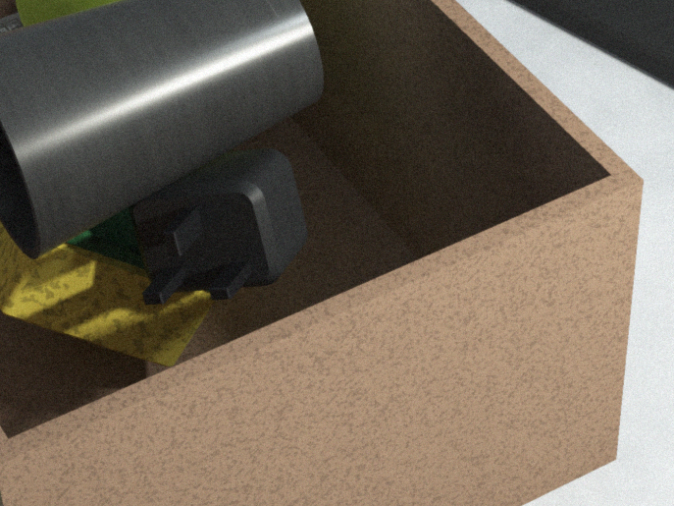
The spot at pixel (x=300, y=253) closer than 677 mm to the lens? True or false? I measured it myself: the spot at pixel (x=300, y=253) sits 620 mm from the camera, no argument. true
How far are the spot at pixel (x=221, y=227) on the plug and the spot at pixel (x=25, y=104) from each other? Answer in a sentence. The distance from the spot at pixel (x=221, y=227) on the plug to the spot at pixel (x=25, y=104) is 61 mm.
